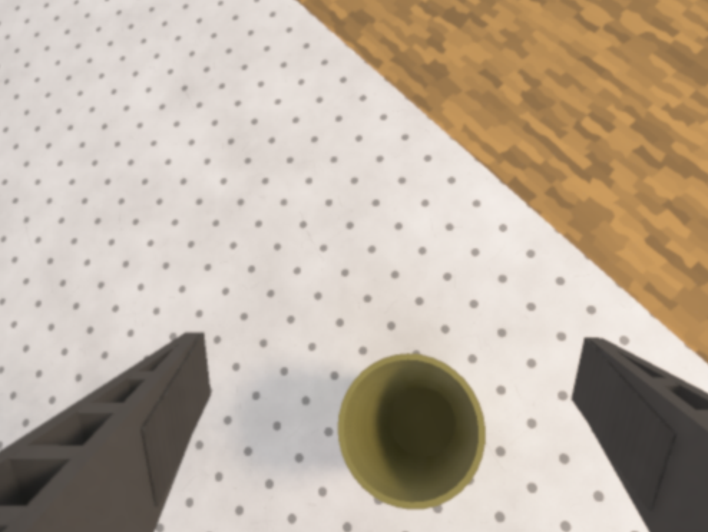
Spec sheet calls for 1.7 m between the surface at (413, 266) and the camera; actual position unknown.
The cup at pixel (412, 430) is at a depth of 0.291 m.
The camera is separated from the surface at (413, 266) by 0.325 m.
